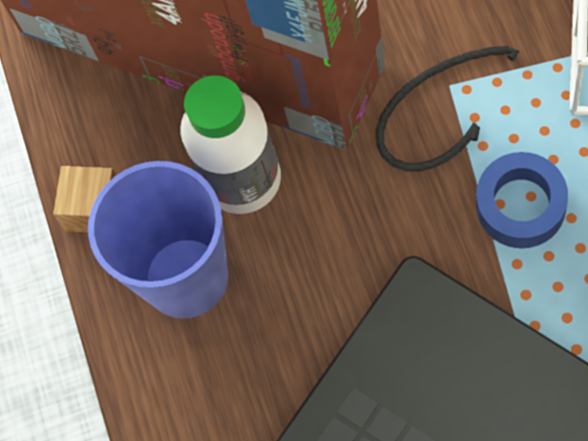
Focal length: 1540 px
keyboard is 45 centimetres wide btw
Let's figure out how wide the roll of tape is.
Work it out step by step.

Distance ≈ 86.8 cm
Opposite edges: (476, 200), (567, 200)
Apparent span = 567 - 476 = 91 px
Physical span = distance * apparent span / focal length = 86.8 * 91 / 1540 = 5.1 cm
